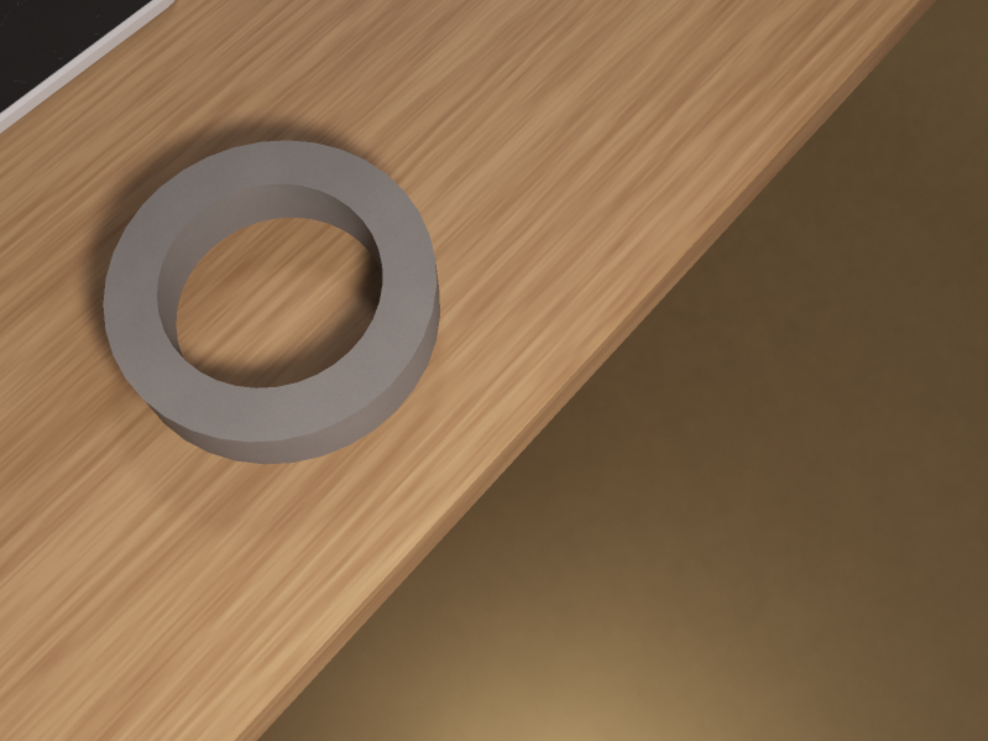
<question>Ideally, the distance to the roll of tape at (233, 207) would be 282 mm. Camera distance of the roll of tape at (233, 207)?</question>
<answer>392 mm</answer>
